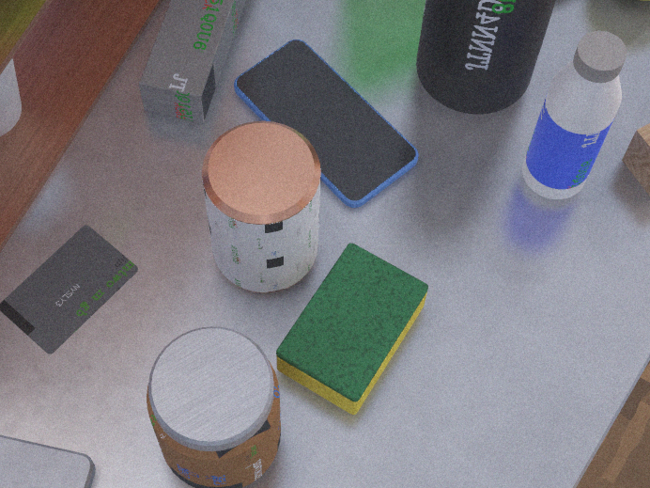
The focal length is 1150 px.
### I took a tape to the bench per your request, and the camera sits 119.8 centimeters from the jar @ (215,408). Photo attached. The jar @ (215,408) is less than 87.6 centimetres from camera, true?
no

